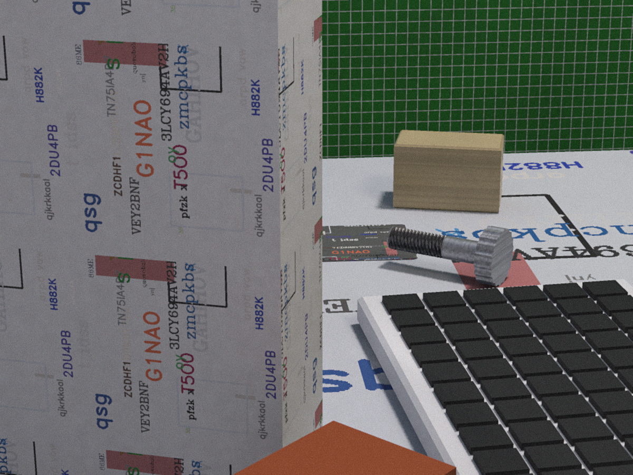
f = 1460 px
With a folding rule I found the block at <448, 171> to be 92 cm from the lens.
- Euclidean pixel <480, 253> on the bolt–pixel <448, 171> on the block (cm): 13.7
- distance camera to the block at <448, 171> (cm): 92
